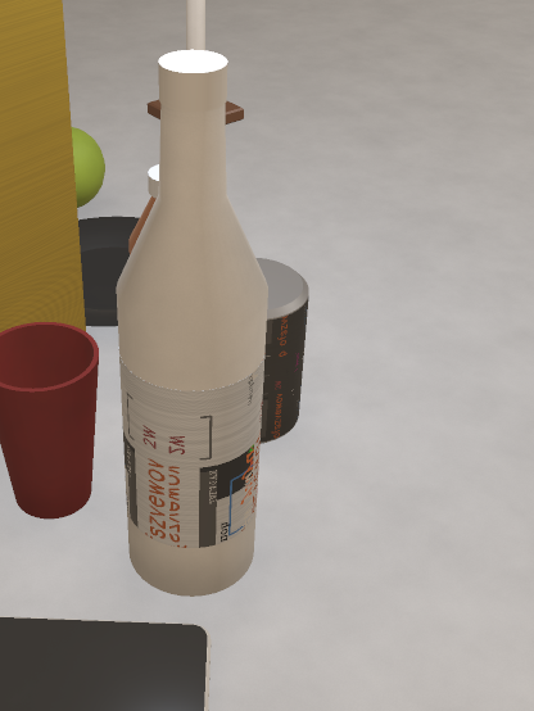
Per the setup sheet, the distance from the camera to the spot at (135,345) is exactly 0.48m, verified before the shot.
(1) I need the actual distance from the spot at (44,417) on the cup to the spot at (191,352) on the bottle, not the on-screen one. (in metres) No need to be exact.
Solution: 0.13
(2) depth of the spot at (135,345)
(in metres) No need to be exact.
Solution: 0.48
